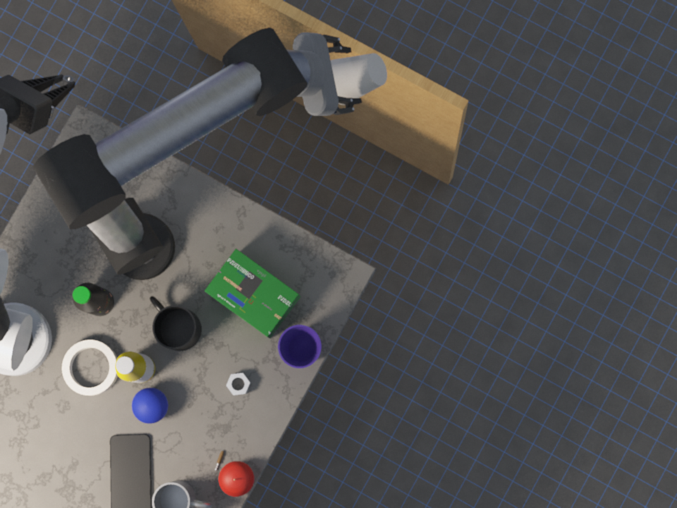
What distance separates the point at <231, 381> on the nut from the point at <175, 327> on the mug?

Approx. 0.15 metres.

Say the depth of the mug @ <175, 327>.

Approx. 2.83 metres.

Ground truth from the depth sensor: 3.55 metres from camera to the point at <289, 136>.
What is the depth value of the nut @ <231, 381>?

Approx. 2.81 metres.

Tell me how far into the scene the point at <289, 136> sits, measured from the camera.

3.55 metres.

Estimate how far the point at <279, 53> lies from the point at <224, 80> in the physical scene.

Approx. 0.1 metres.

